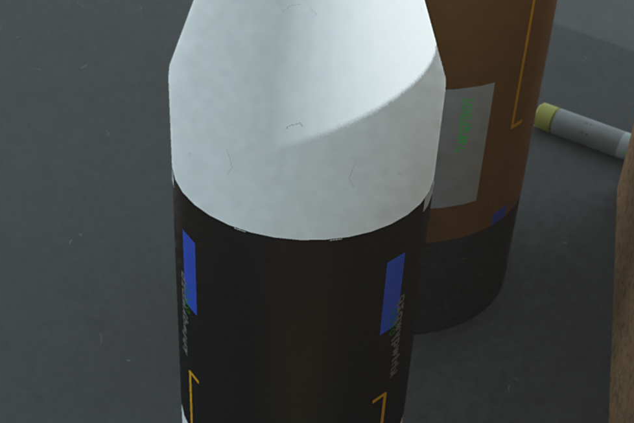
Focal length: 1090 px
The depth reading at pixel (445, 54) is 0.311 meters.
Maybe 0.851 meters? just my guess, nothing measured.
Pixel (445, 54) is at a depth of 0.311 meters.
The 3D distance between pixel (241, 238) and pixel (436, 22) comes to 0.107 meters.
